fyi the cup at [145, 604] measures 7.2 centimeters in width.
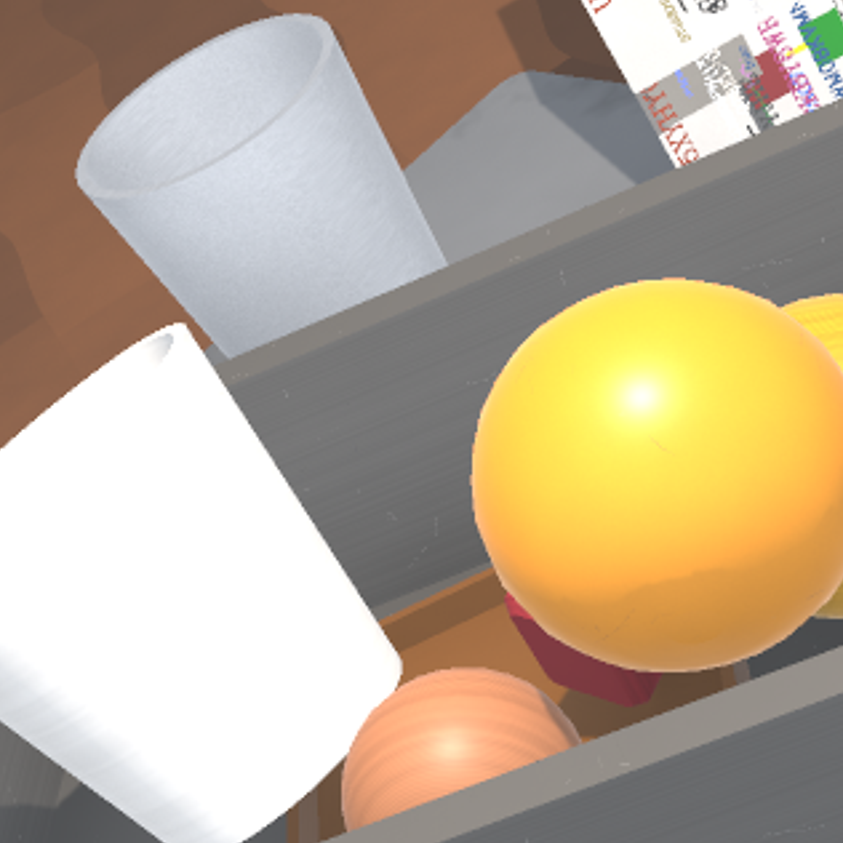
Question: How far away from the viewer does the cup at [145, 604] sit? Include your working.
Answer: Actual size = 7.2 cm (your figure)
Endpoints: (30, 743), (286, 487)
Apparent size = sqrt((286 - 30)^2 + (743 - 487)^2) = 362 px
Focal length: about 3010 px
Distance from the camera = focal length * actual size / apparent size = 3010 * 7.2 / 362 = 59.9 cm
